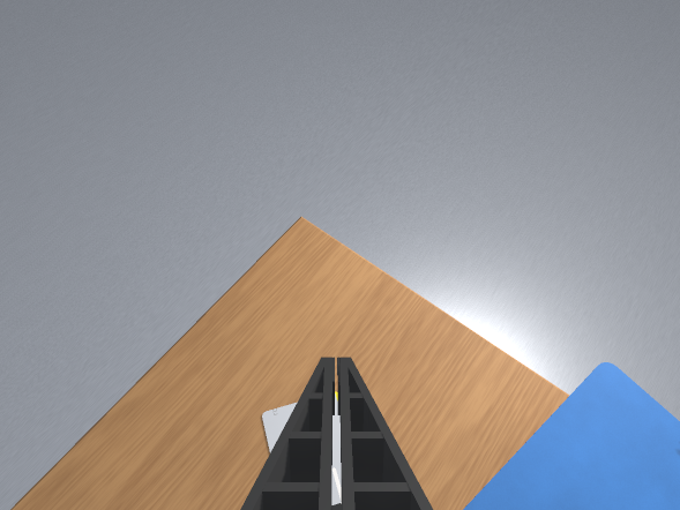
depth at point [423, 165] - 1.376 metres
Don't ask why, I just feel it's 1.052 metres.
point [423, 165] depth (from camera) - 1.376 metres
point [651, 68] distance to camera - 1.613 metres
